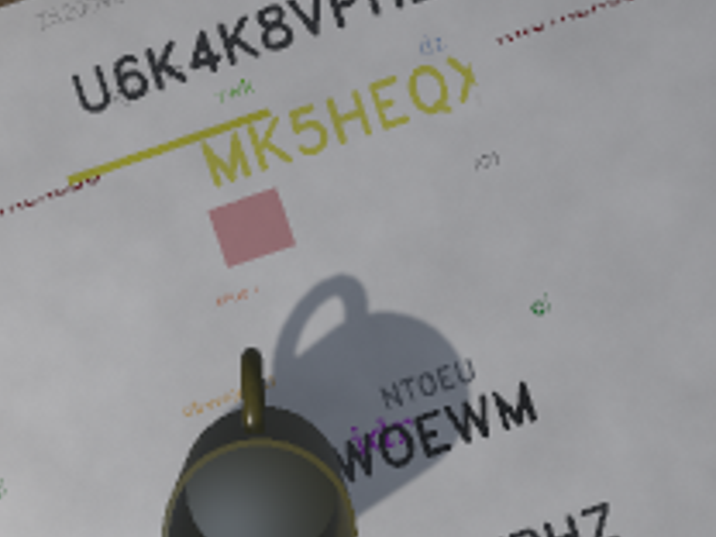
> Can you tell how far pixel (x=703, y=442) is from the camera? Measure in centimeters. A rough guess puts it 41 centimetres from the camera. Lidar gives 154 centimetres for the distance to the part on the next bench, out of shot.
53 centimetres
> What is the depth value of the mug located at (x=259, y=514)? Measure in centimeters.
50 centimetres
